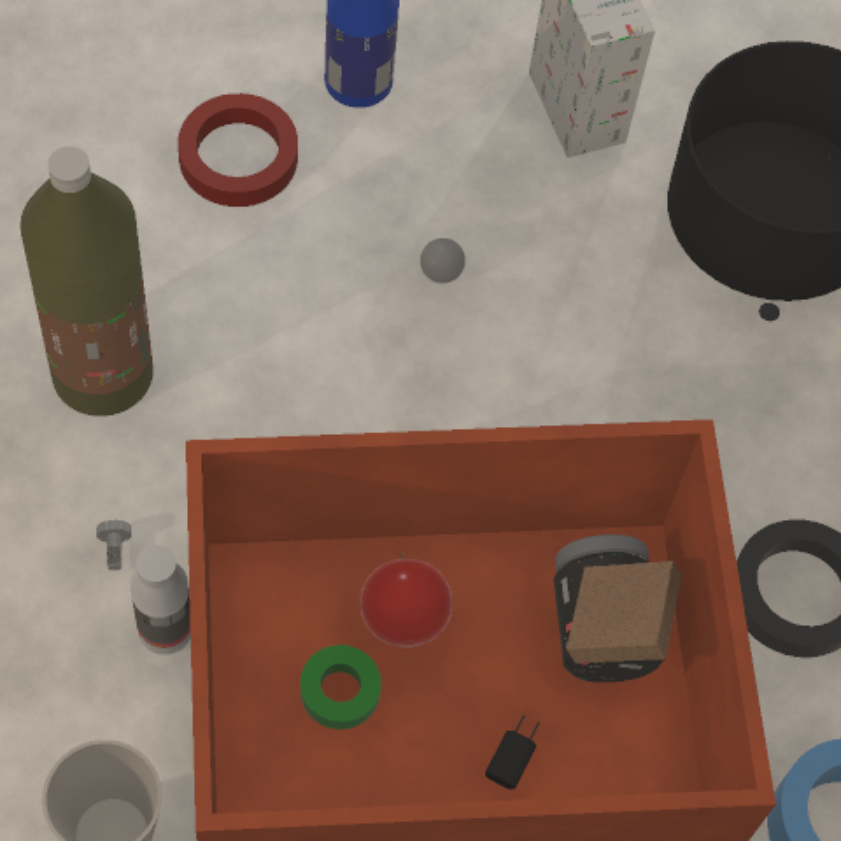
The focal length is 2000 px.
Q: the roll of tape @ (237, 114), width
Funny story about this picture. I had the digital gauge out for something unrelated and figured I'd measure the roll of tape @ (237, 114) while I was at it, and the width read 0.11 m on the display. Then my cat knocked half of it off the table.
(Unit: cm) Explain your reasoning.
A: Real size = 11.0 cm (your figure)
So the width is 11.0 cm.
